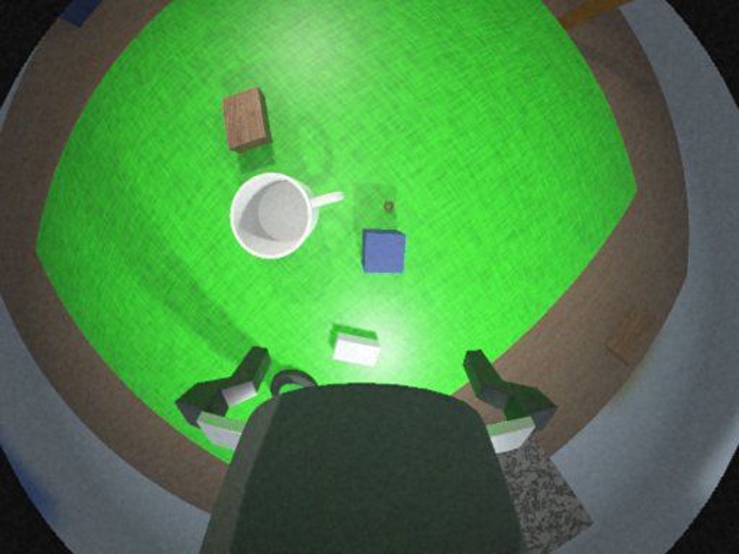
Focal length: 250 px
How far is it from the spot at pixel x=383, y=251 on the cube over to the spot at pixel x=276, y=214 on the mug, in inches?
~6.2 inches

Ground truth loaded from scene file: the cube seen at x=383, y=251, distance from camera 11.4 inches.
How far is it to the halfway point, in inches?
Going by the figure you gave, it's 5.7 inches.

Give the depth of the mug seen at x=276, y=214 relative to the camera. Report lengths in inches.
11.9 inches.

